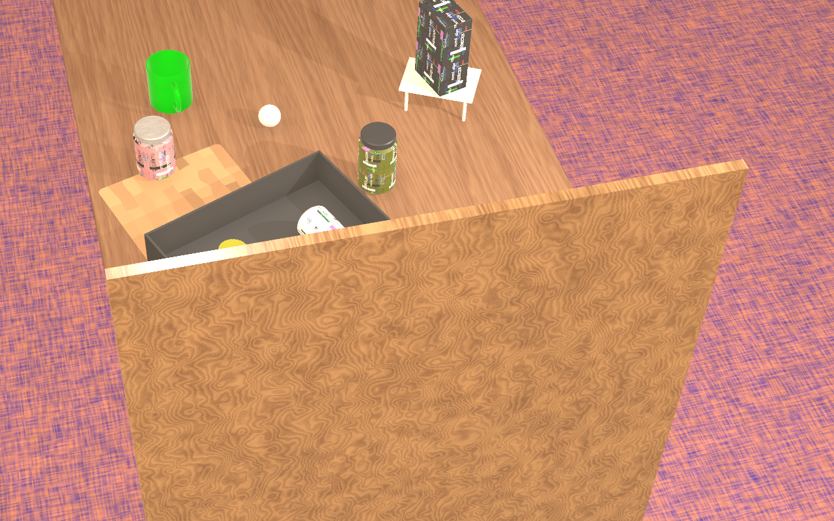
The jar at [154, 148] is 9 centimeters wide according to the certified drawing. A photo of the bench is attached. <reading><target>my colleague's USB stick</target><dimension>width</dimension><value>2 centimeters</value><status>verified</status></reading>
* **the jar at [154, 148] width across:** 9 centimeters.
